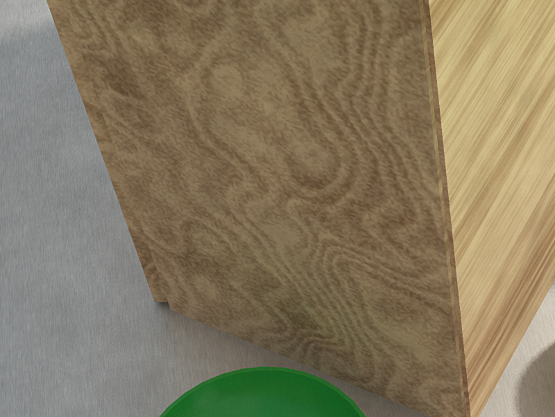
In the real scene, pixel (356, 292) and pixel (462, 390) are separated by 104 mm, point to point.
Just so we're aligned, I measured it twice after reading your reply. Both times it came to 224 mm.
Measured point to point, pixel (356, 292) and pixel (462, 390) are 224 mm apart.
